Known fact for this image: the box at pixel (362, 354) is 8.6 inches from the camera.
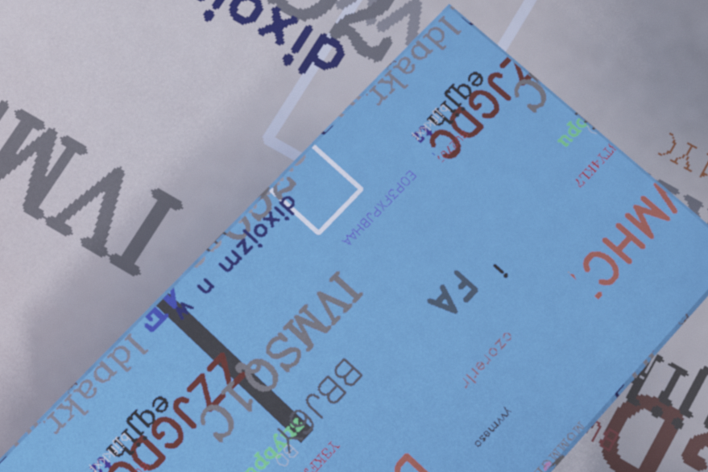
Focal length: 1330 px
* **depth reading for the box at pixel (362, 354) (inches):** 8.6
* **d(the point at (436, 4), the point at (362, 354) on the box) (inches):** 4.9
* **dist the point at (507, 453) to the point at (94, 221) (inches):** 5
